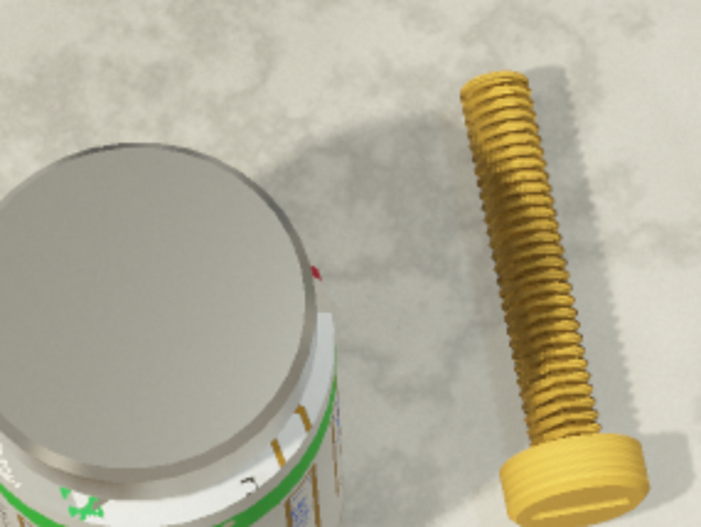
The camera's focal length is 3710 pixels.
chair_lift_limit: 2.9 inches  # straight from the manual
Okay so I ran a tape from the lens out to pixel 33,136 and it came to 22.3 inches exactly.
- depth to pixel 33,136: 22.3 inches
